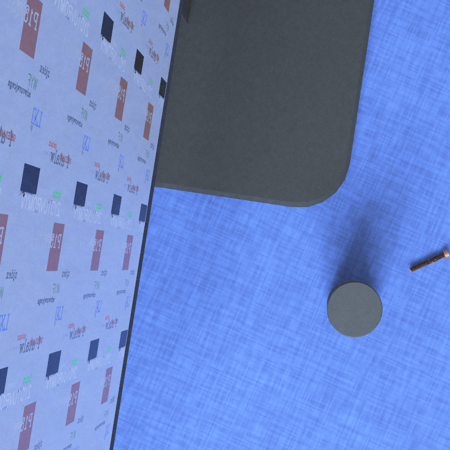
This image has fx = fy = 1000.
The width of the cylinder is 1 inch.
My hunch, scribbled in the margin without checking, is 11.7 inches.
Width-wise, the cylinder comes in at 1 inch.
